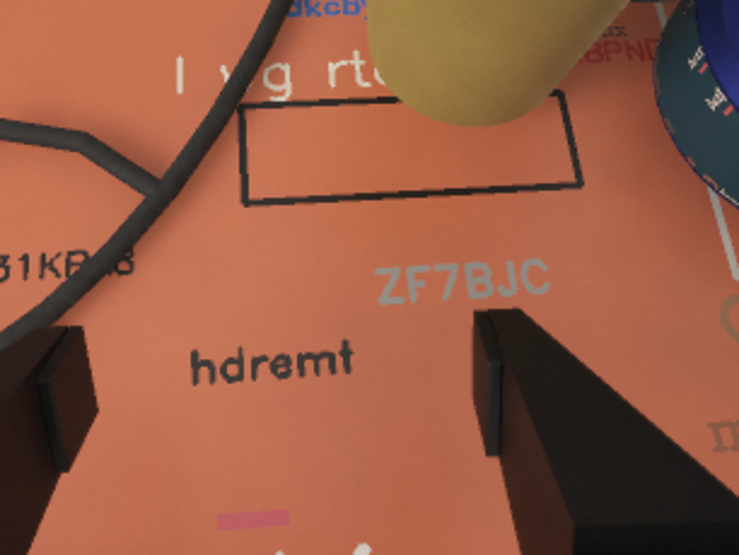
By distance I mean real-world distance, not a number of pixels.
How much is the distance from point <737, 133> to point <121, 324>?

0.149 m

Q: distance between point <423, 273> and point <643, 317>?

0.054 m

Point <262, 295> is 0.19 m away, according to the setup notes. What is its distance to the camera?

0.19 m

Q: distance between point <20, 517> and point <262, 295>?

0.081 m

